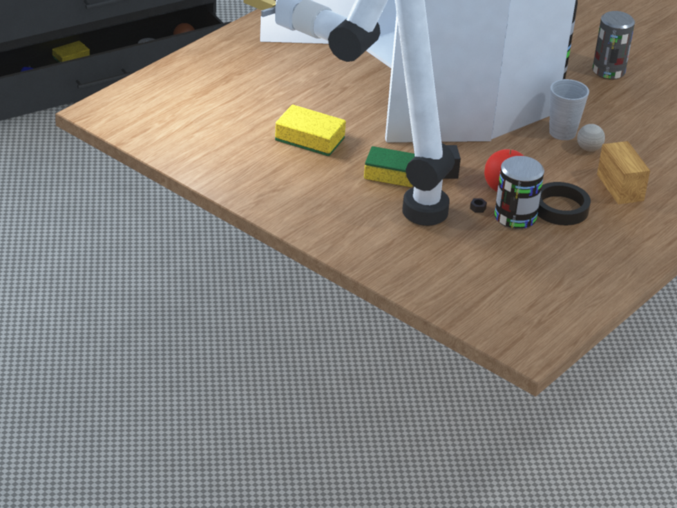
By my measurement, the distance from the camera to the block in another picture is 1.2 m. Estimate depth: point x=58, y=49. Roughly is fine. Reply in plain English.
Point x=58, y=49 sits about 5.1 m away.
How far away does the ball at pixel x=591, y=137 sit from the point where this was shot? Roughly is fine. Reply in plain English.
I'd estimate 3.2 m.
